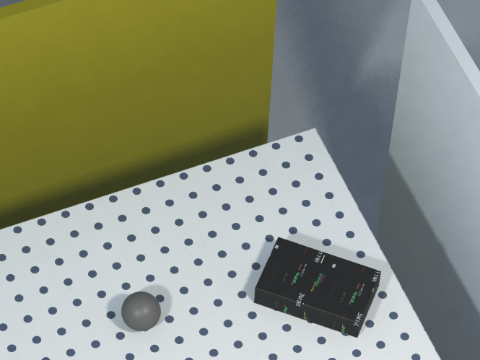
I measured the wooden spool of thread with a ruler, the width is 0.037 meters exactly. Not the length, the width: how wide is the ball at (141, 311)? 0.06 meters.
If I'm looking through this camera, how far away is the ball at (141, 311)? 3.02 meters.
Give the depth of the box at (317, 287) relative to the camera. 3.06 meters.
